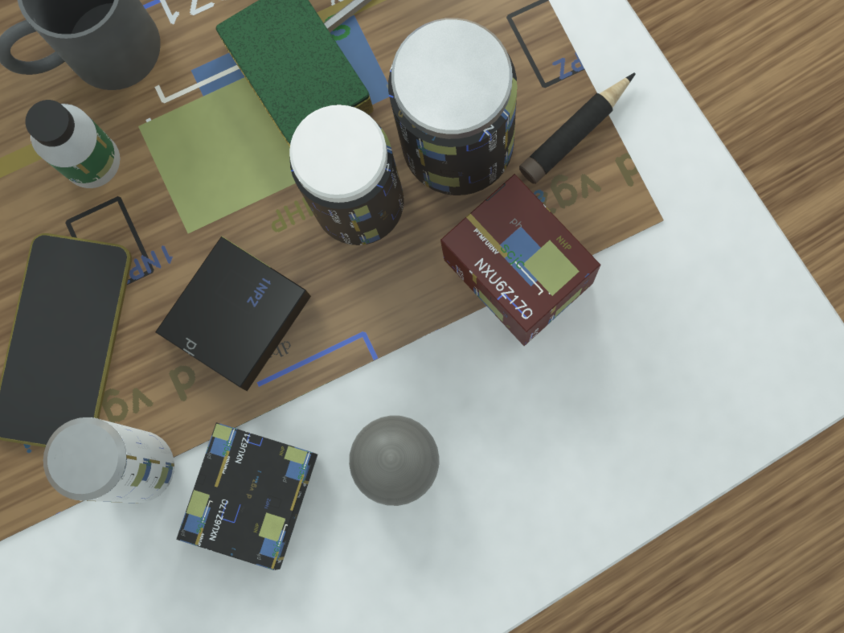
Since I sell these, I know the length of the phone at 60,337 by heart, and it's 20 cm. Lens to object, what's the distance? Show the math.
Physical size = 20.0 cm (given)
Endpoints: (39, 445), (83, 239)
Apparent size = sqrt((83 - 39)**2 + (445 - 239)**2) = 211 px
Focal length ~ 1280 px
Distance from the camera = focal length * physical size / apparent size = 1280 * 20.0 / 211 = 121.3 cm
